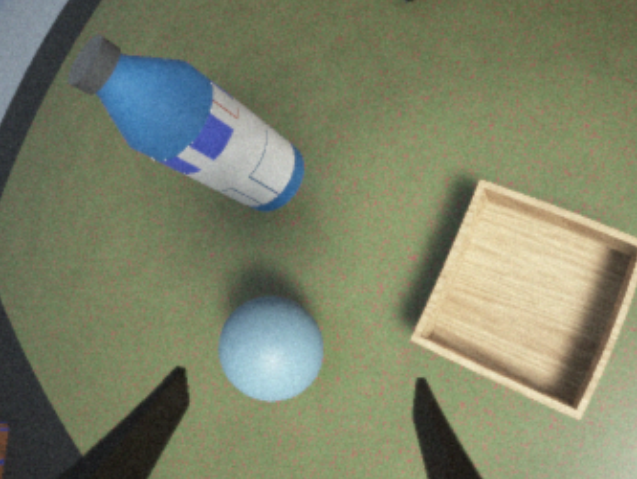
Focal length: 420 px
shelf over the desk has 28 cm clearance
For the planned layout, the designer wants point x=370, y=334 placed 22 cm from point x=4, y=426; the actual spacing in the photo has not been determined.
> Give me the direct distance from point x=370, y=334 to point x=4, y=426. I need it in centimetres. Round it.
280 cm
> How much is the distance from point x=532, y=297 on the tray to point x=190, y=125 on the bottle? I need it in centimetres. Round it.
22 cm
